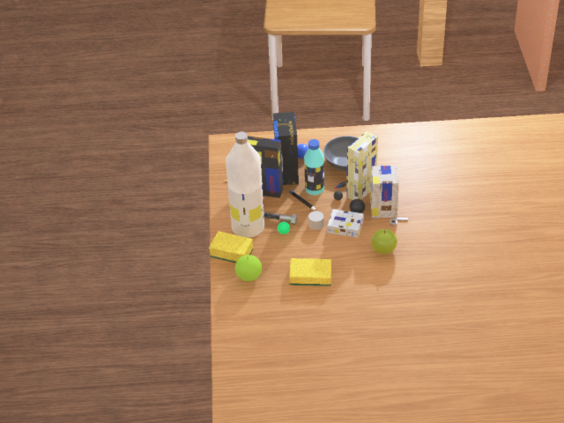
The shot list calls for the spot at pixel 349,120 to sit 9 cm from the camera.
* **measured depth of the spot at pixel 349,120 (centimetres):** 478
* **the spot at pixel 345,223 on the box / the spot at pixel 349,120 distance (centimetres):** 183
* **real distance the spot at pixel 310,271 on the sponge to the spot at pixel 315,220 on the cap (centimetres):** 19
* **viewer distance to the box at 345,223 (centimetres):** 300
